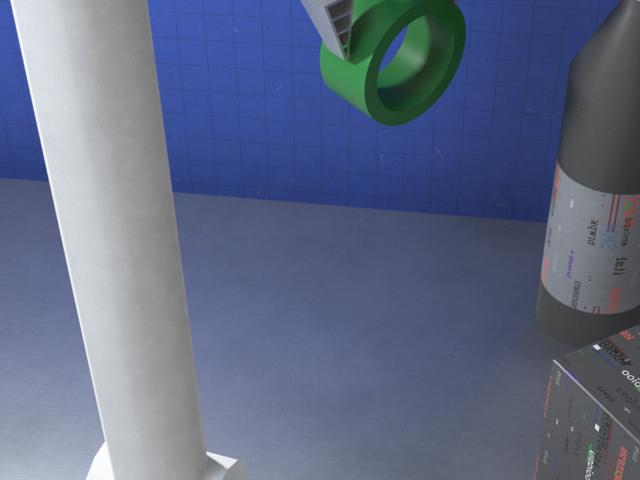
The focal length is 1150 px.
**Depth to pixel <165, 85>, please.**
111.5cm

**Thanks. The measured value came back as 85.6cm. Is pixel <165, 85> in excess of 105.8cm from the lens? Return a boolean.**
False

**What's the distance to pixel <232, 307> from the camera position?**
75.6cm

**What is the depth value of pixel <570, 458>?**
52.8cm

